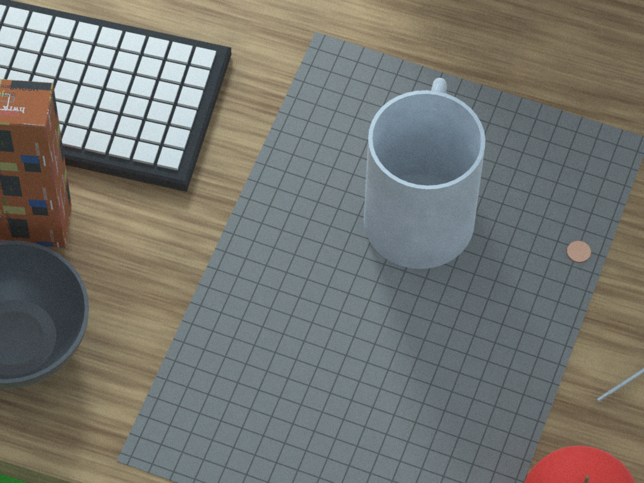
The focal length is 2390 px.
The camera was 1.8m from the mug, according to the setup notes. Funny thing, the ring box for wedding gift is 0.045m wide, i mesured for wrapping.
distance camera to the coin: 1.79m
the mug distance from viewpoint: 1.8m
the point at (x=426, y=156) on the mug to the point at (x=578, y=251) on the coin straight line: 0.13m
